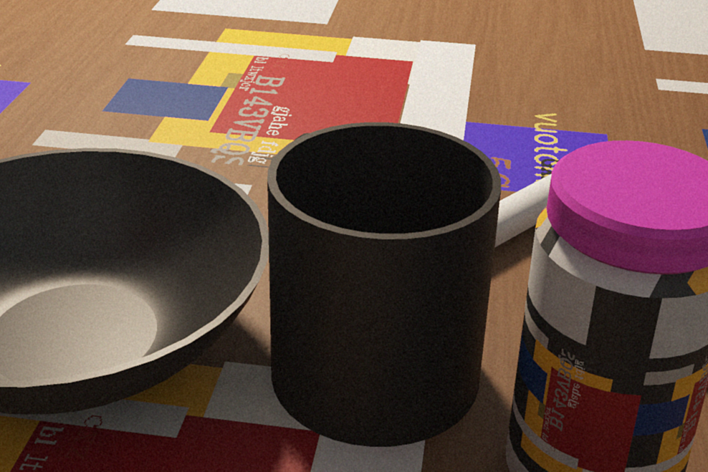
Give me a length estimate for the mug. 0.121 meters
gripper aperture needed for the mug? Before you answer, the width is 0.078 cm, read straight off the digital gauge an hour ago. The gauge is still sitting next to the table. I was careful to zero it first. Roughly 0.078 meters. The 0.078 cm figure must have the wrong number or unit.
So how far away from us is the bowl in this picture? 0.454 meters
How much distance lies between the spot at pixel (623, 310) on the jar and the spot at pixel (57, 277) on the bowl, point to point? 0.259 meters
